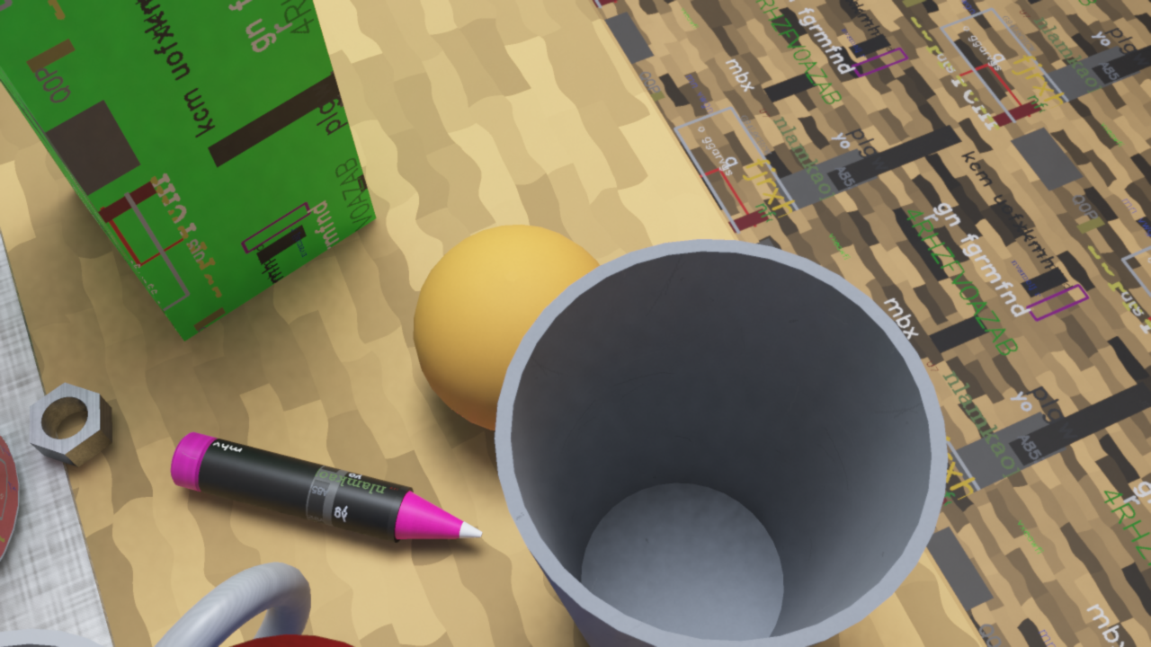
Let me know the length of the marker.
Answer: I make the marker about 87mm.
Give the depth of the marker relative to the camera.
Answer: About 316mm.
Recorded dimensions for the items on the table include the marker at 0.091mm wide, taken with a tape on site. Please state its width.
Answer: About 15mm, going by the photo. Is 0.091mm a typo?
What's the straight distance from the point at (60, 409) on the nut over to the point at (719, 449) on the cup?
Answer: About 187mm, straight-line.
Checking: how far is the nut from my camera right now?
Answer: 337mm or so.
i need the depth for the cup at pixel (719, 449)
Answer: The camera is 309mm from the cup at pixel (719, 449).
